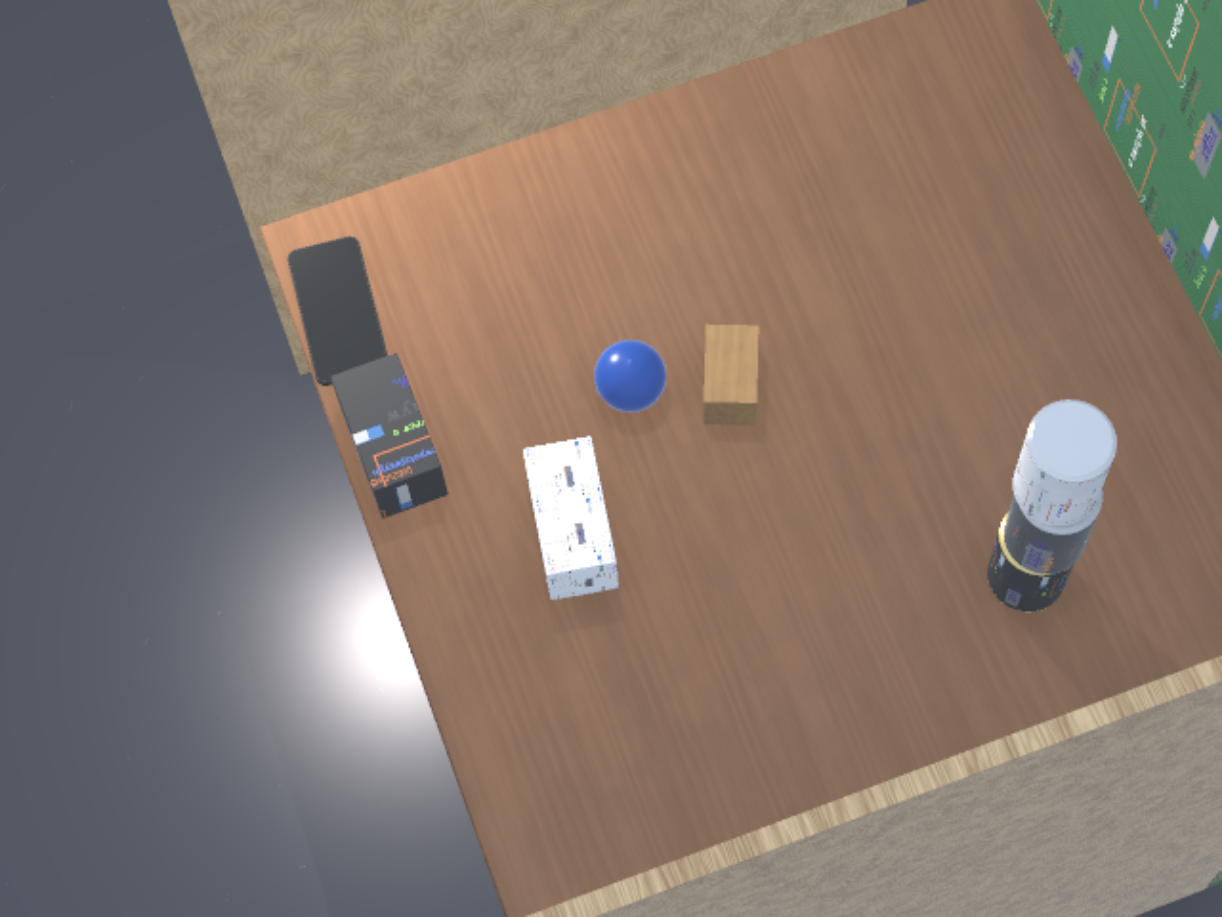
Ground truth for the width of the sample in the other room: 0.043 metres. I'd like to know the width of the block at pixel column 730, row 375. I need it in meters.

Maybe 0.05 meters.

